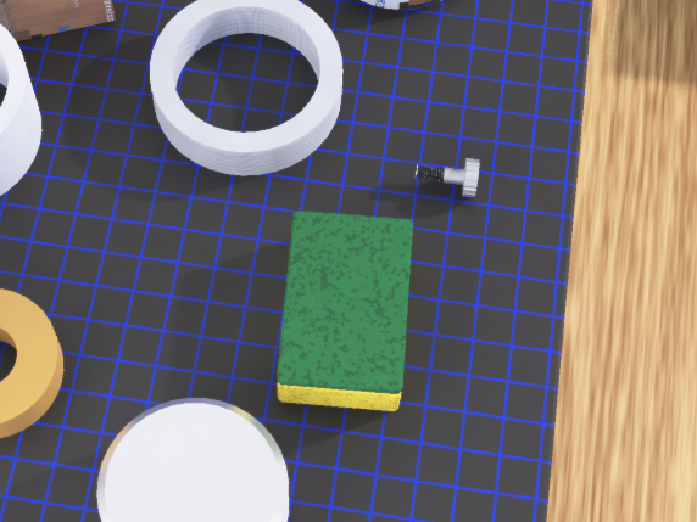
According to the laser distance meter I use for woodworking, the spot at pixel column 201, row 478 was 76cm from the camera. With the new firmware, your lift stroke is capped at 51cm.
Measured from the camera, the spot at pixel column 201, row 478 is 76cm away.
